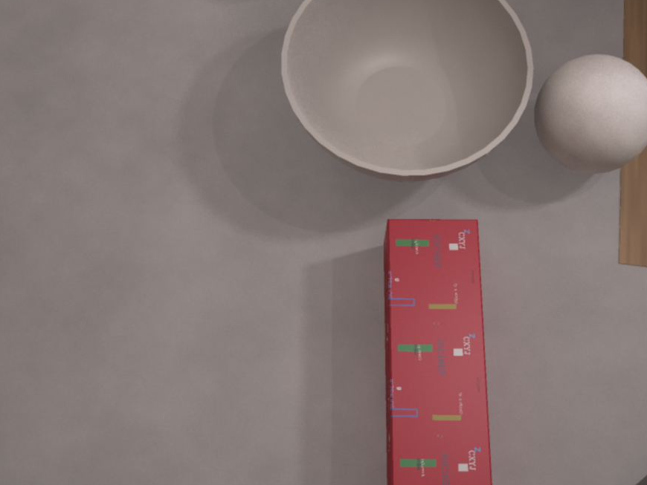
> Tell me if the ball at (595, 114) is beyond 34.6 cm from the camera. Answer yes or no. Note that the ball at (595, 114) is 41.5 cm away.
yes
